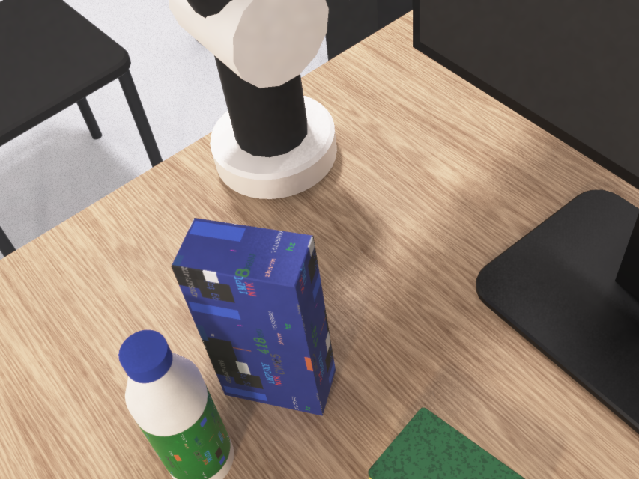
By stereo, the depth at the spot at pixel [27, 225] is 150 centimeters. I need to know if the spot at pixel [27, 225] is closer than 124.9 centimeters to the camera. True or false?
False
